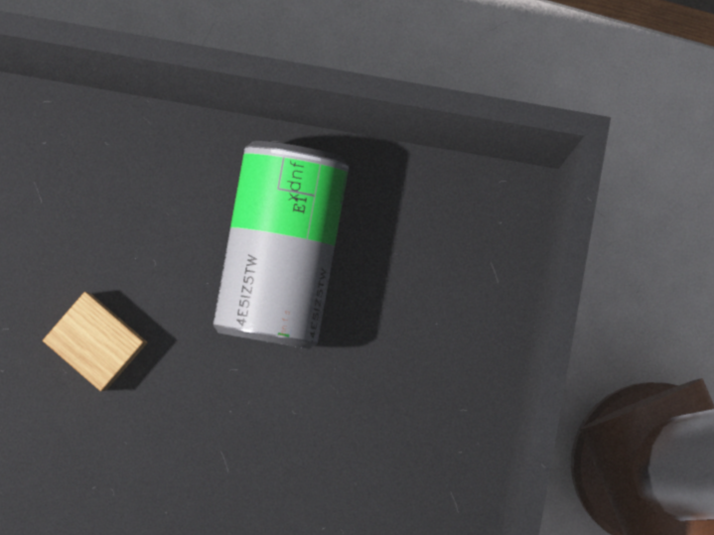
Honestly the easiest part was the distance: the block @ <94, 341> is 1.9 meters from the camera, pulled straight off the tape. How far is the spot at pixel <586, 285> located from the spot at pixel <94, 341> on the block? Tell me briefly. 0.4 meters
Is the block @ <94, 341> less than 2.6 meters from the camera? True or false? true
